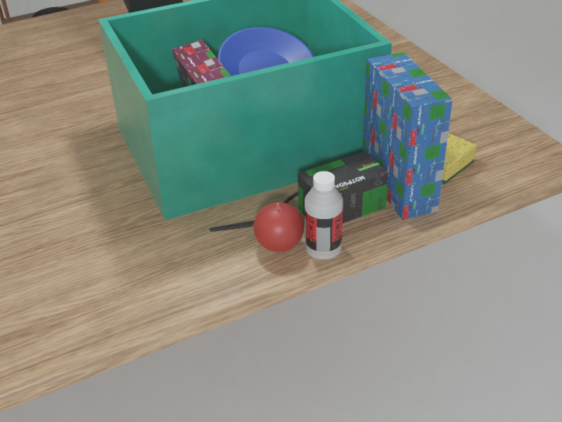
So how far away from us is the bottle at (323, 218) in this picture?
It's about 108.3 cm away.
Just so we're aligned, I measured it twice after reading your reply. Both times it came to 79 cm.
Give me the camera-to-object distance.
I'll go with the given 79 cm.
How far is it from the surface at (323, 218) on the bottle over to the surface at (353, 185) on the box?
7.5 cm
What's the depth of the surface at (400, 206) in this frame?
That's 86.8 cm.
